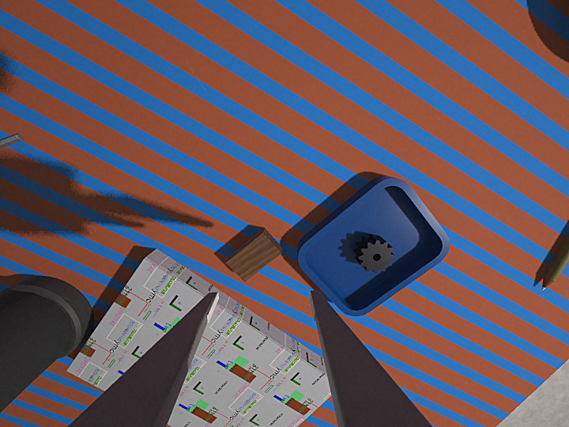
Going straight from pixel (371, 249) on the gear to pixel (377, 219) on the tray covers 1.2 inches.
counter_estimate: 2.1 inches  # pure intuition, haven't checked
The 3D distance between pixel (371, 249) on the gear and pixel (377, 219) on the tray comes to 1.2 inches.
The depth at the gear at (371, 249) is 8.5 inches.
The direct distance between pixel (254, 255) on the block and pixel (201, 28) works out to 7.6 inches.
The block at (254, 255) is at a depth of 8.7 inches.
